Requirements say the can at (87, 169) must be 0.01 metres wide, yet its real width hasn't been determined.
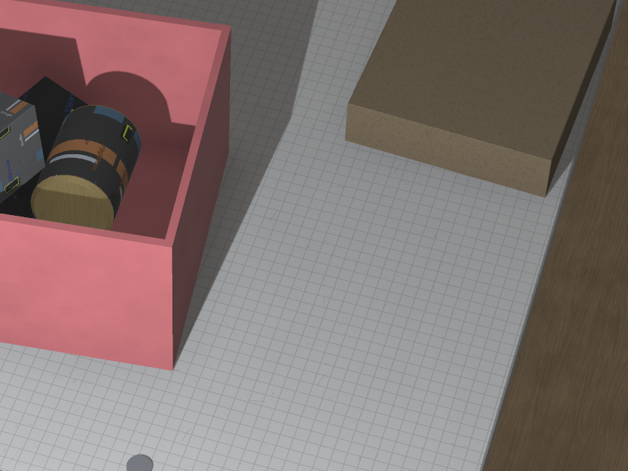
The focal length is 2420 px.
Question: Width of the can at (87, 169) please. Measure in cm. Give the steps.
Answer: Distance: about 209.8 cm
Endpoints: (49, 154), (127, 184)
Span in pixels = sqrt((127 - 49)^2 + (184 - 154)^2) = 84 px
True span = distance * span in pixels / focal length = 209.8 * 84 / 2420 = 7.3 cm
